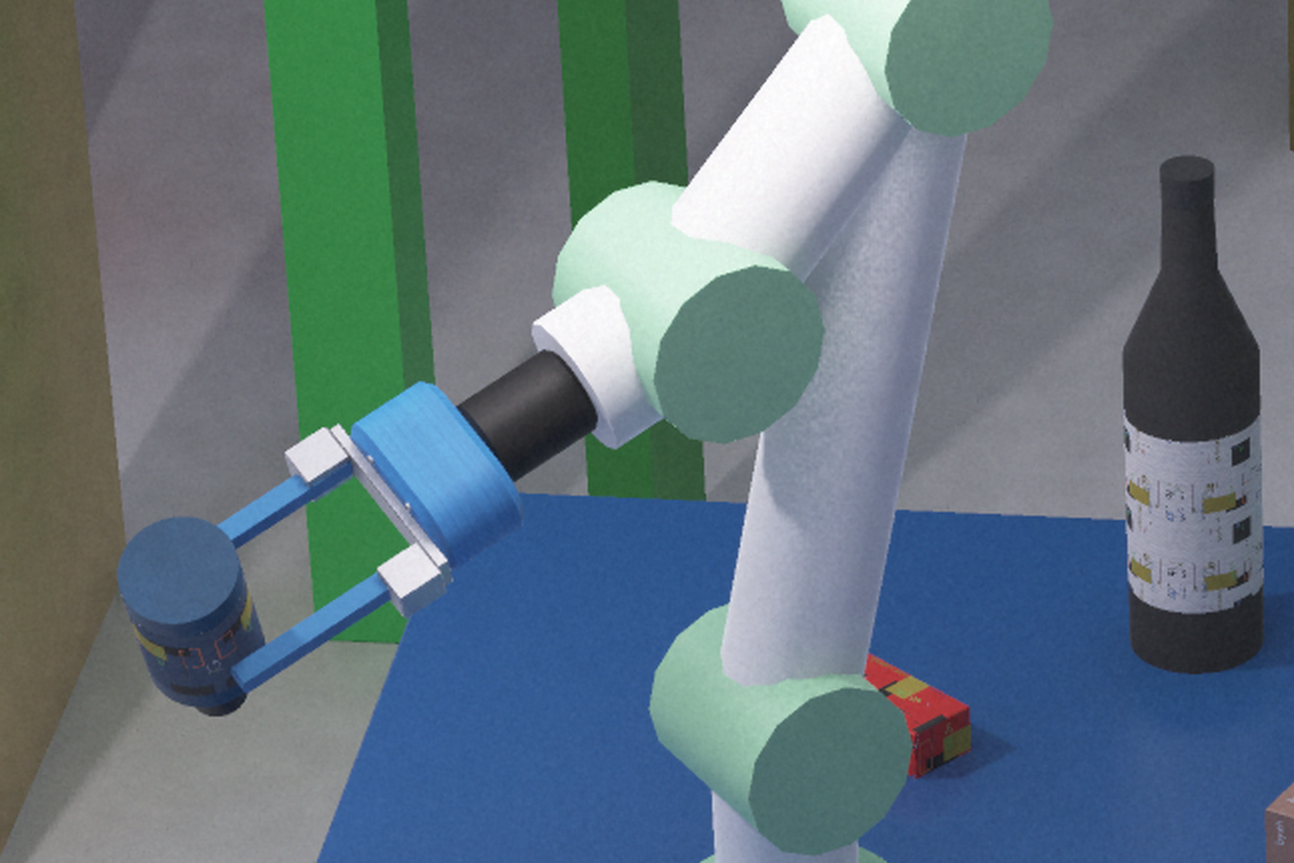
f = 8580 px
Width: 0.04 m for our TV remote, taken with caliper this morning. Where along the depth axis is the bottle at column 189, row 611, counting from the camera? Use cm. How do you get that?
Actual span ≈ 5.9 cm
Endpoints: (137, 636), (252, 598)
Apparent span = √((252 - 137)² + (636 - 598)²) = 121 px
Distance from the camera = focal length × actual span / apparent span = 8580 × 5.9 / 121 = 418.4 cm
